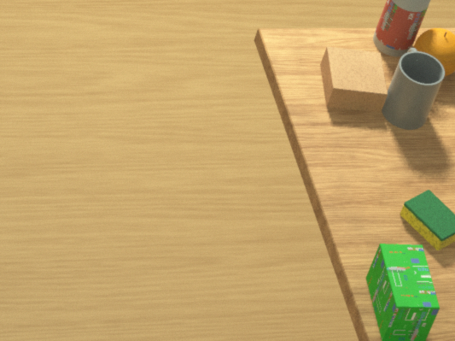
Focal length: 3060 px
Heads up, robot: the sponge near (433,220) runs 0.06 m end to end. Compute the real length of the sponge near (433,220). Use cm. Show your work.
True size = 6.0 cm (from the question)
There's nothing to calculate: the length is 6.0 cm.
